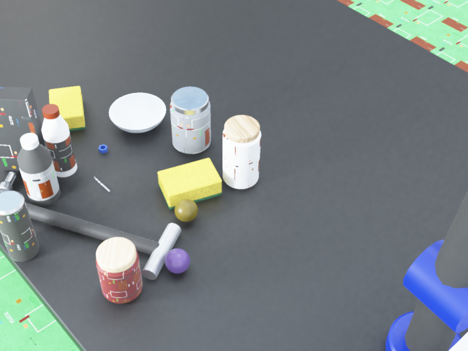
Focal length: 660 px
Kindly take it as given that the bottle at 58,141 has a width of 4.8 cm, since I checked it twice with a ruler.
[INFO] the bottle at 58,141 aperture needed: 4.8 cm.
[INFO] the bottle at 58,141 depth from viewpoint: 123.4 cm.
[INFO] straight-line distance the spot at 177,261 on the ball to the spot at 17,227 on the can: 26.8 cm.
